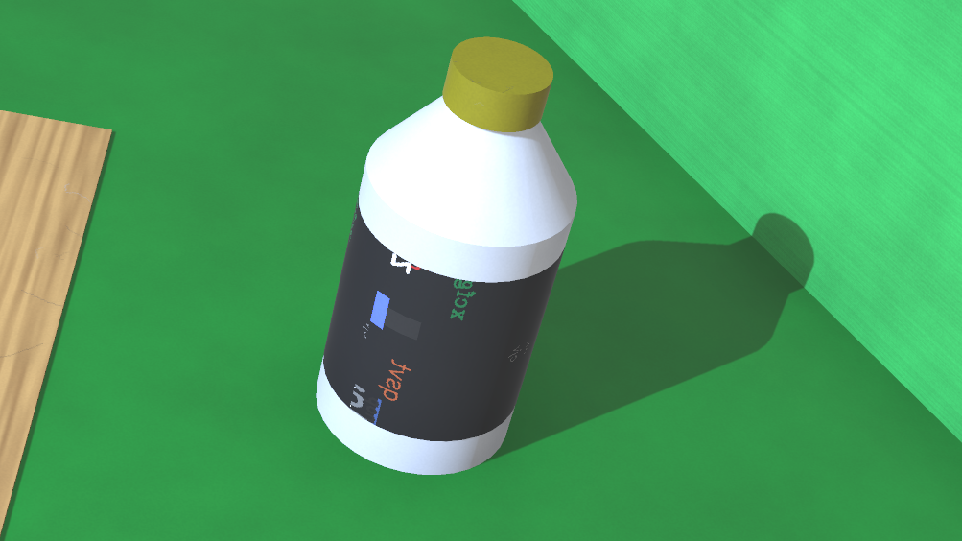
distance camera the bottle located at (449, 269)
I'd estimate 548 mm.
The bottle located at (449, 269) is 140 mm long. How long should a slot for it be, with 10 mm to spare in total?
That would be 150 mm.
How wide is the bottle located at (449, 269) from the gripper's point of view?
62 mm wide.
